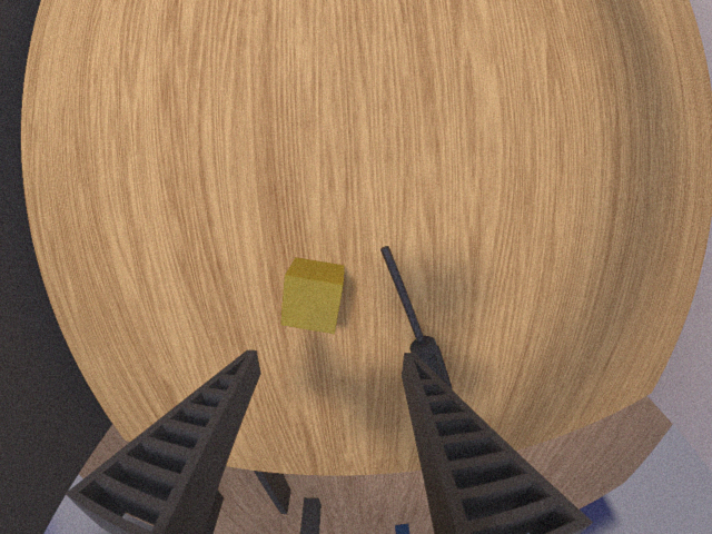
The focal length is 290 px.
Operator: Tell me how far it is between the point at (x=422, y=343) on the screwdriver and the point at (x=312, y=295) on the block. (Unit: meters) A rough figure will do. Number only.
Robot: 0.1
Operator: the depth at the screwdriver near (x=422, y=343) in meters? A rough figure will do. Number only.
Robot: 0.21
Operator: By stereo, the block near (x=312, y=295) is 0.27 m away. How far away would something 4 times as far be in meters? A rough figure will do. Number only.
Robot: 1.08
